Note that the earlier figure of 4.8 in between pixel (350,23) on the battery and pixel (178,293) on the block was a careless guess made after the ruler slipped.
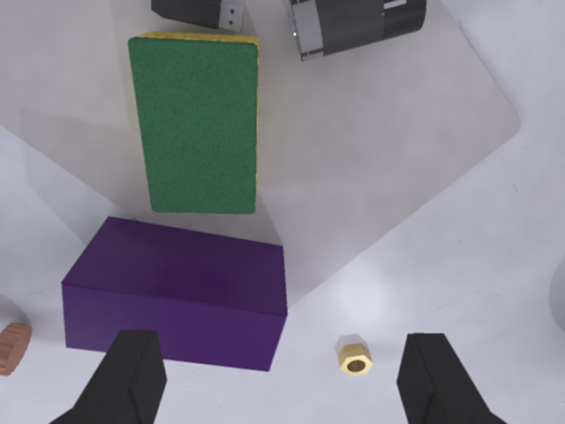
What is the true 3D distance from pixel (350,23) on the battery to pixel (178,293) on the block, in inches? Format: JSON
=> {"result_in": 6.5}
